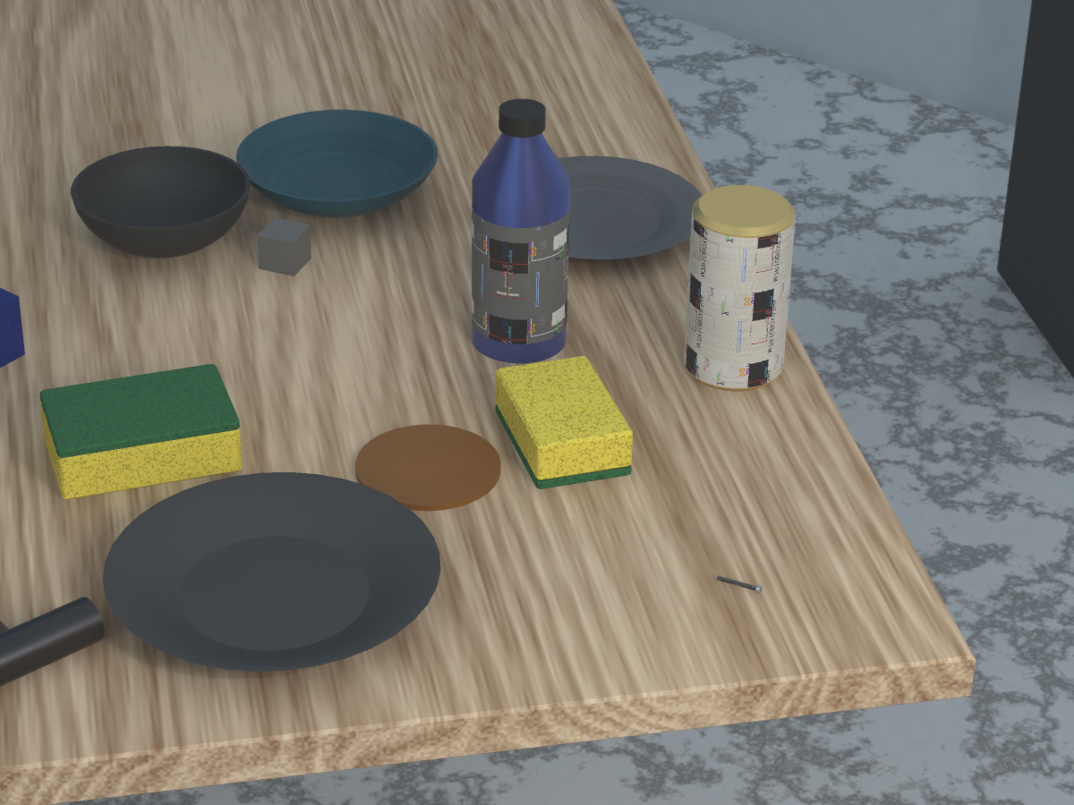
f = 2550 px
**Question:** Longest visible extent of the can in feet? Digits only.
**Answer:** 0.4

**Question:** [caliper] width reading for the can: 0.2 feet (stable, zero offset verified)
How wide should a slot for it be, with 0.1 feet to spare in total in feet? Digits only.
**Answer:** 0.3

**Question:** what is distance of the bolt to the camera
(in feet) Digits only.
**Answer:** 4.6

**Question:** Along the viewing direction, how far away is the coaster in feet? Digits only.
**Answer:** 4.9

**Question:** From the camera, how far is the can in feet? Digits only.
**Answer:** 5

